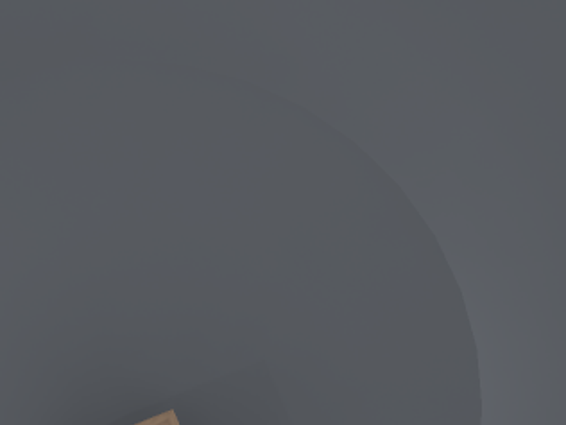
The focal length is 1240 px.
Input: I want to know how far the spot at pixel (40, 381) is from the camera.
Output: I'd estimate 25 centimeters.
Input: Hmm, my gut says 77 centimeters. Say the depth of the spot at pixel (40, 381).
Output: The depth is 25 centimeters.
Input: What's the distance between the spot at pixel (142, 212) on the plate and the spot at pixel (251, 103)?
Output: That's roughly 3 centimeters.
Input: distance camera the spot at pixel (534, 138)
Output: The depth is 23 centimeters.
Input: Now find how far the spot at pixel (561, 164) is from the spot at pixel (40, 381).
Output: Looks like 11 centimeters.
